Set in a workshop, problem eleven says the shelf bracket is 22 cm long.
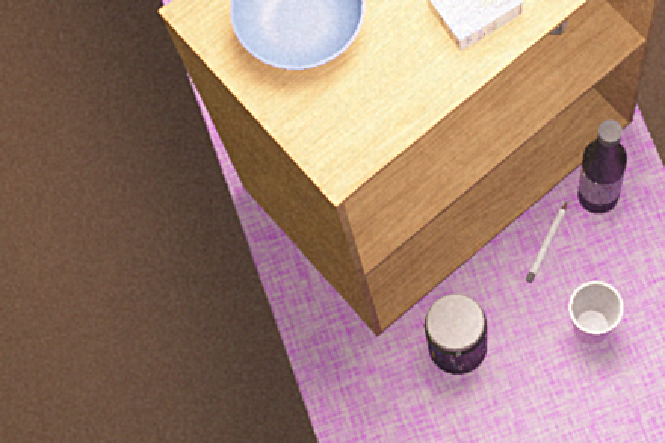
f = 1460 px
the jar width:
8 cm
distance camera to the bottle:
193 cm
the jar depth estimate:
190 cm
